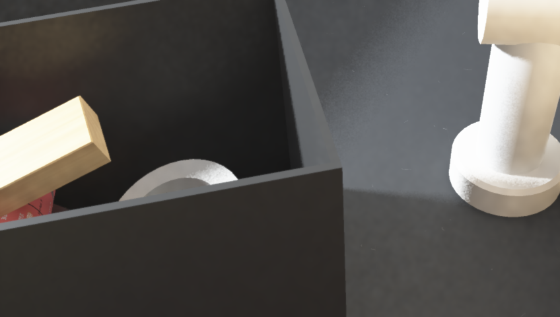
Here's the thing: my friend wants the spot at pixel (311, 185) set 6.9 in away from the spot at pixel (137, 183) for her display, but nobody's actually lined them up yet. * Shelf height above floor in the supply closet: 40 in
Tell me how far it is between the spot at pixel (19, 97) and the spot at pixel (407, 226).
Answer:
13.3 in
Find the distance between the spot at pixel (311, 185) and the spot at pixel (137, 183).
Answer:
8.1 in
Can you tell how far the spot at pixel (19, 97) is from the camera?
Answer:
20.9 in
